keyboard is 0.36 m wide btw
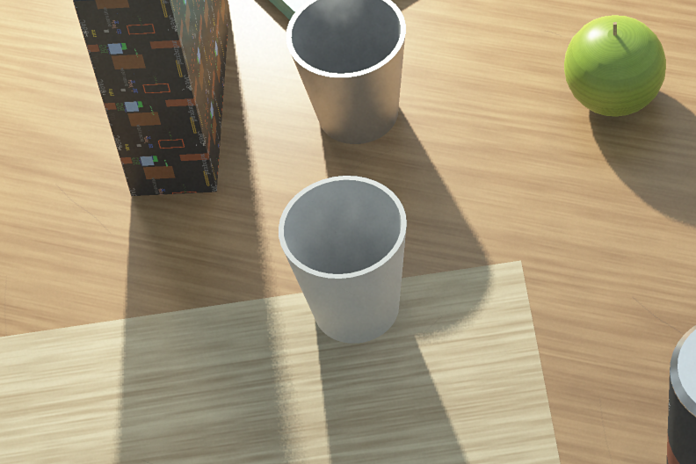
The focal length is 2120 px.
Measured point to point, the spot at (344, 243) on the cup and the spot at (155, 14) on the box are 0.18 m apart.
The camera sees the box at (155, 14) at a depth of 1.23 m.
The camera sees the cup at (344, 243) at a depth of 1.28 m.
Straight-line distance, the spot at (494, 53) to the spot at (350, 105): 0.13 m.
